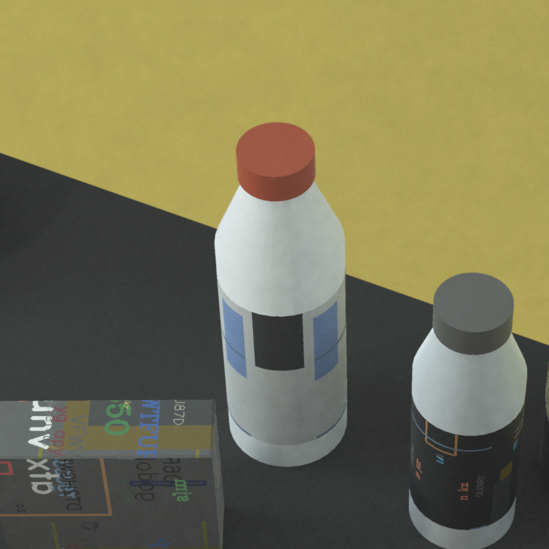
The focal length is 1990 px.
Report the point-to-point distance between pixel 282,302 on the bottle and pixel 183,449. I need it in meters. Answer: 0.069m
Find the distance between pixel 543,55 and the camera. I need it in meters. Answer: 2.157m
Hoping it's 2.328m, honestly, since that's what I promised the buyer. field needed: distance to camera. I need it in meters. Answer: 2.157m
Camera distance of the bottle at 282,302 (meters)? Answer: 0.777m
